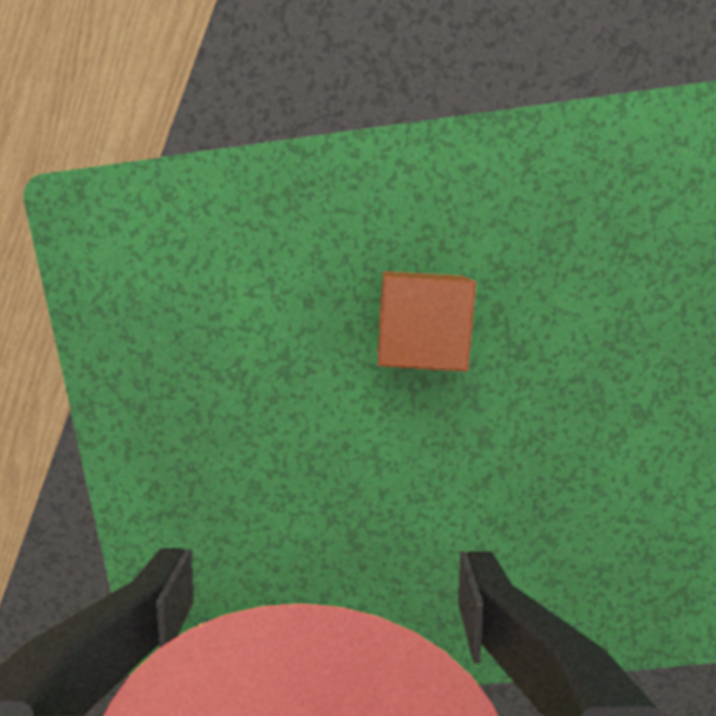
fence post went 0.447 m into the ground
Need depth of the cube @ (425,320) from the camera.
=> About 0.255 m.
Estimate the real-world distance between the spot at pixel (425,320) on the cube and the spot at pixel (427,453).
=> About 0.093 m.
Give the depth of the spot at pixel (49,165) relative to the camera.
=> Depth: 0.975 m.
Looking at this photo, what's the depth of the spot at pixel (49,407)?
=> 1.073 m or so.
